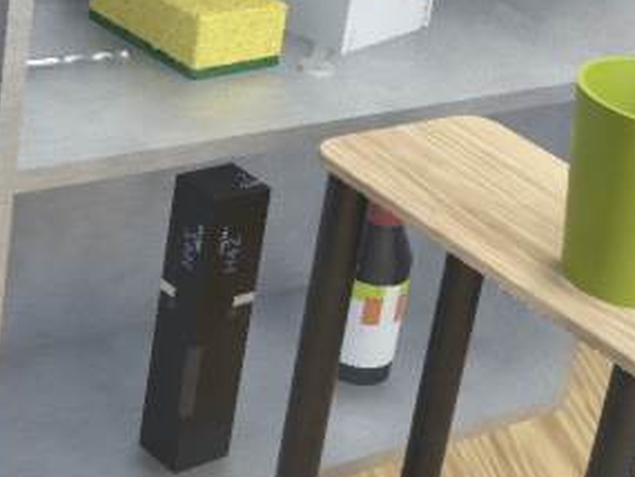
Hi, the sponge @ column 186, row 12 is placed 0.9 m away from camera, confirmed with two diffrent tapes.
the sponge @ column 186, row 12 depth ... 0.9 m.
